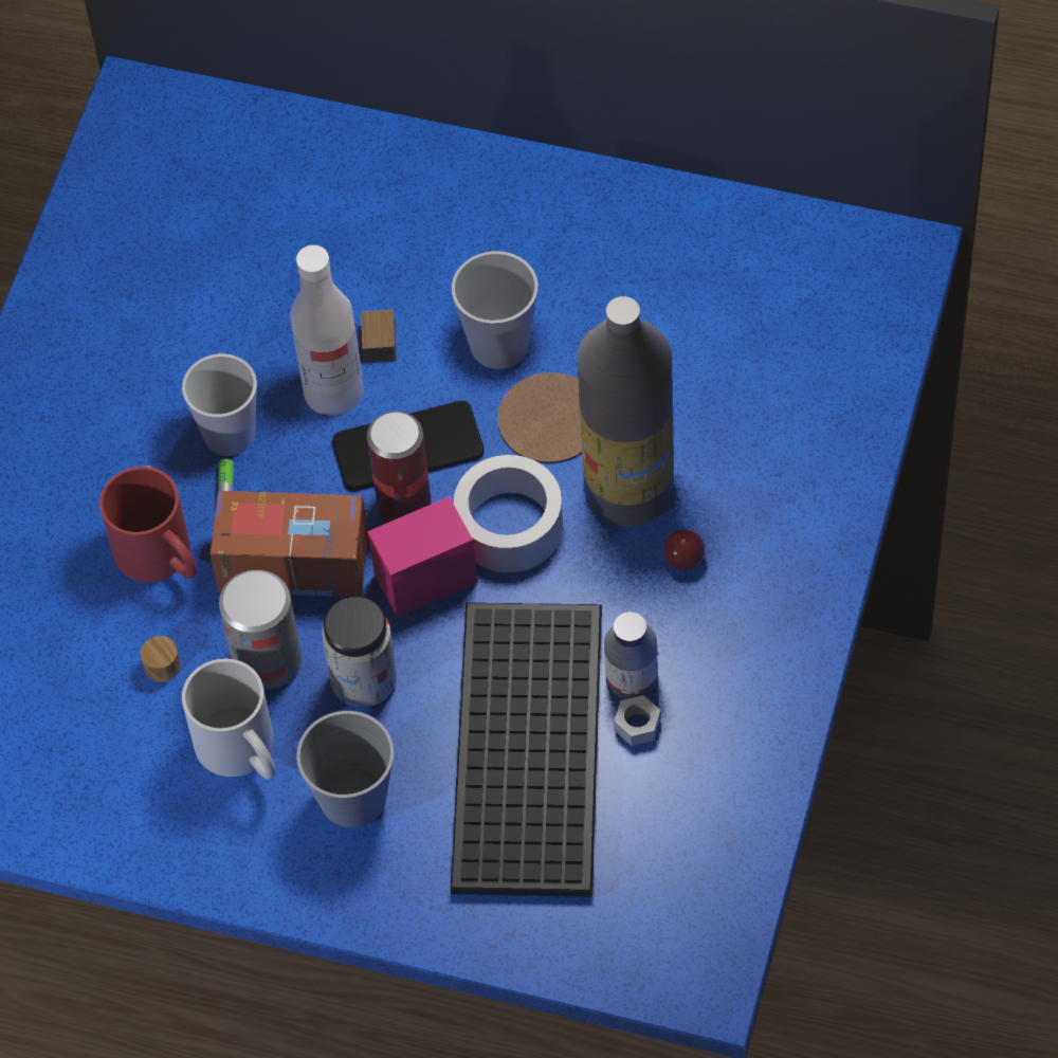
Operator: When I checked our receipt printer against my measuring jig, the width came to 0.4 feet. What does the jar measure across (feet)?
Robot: 0.2 feet
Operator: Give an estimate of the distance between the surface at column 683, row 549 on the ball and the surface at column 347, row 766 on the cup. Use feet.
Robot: 1.3 feet
